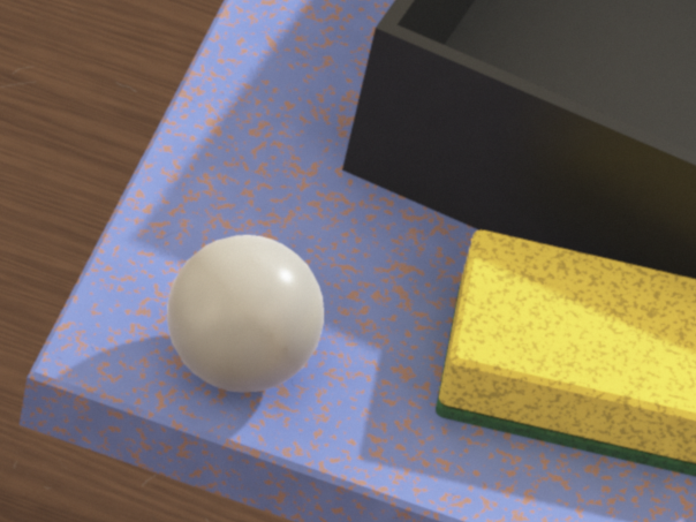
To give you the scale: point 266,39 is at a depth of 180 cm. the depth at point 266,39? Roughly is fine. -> 180 cm.
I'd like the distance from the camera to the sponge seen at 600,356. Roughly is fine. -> The camera is 164 cm from the sponge seen at 600,356.
